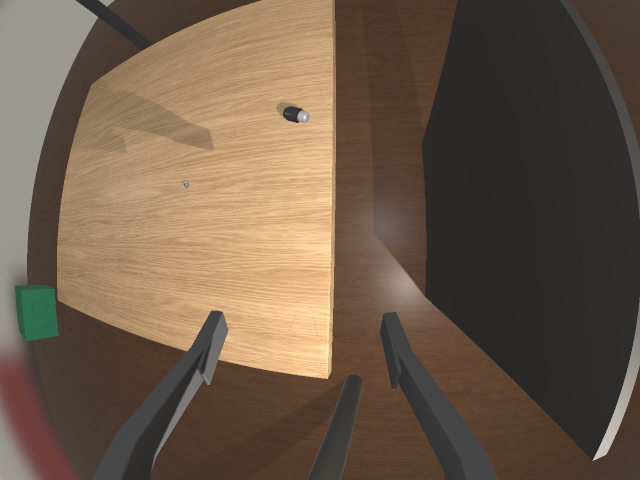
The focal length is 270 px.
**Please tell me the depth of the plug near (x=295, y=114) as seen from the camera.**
Around 33.8 cm

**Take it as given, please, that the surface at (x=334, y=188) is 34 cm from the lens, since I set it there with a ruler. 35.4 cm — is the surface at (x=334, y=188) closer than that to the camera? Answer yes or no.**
Yes

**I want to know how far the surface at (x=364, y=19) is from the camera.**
Around 122.1 cm

